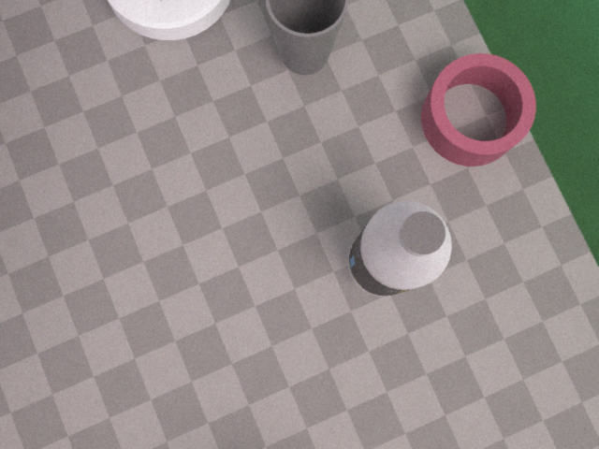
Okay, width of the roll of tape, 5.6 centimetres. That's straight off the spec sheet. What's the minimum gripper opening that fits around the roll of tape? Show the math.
Actual size = 5.6 cm (given)
There's nothing to calculate: the width is 5.6 cm.
